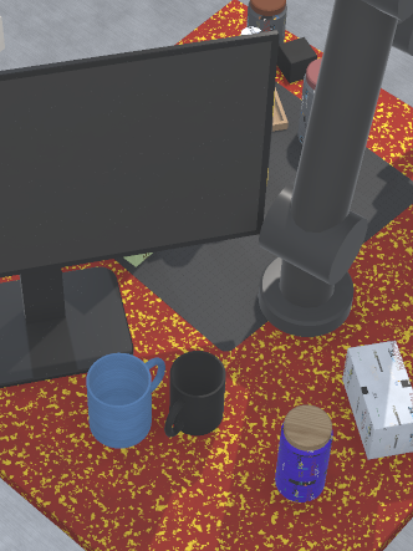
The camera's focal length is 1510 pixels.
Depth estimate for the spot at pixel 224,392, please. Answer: approx. 1.97 m
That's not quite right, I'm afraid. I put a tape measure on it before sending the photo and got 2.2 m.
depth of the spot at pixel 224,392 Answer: 2.2 m
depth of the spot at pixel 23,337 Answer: approx. 2.32 m
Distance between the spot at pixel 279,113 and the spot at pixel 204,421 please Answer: approx. 0.66 m
